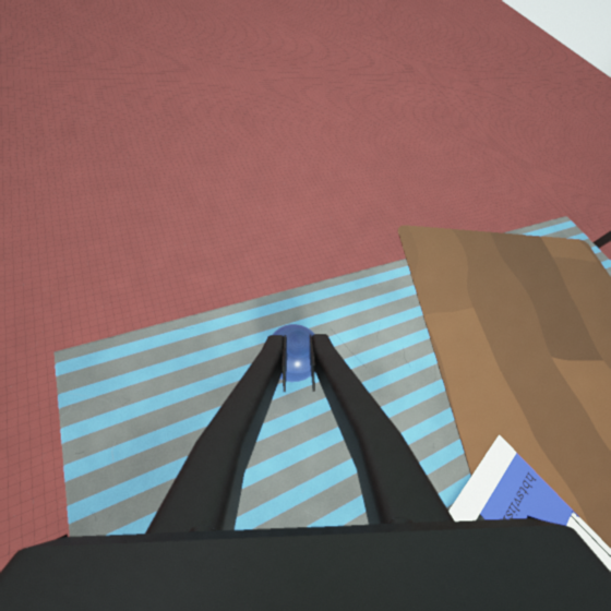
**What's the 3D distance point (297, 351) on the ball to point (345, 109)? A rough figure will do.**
210 centimeters

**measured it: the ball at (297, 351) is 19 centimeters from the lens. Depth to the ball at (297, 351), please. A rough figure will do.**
19 centimeters

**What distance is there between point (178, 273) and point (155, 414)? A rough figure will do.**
98 centimeters

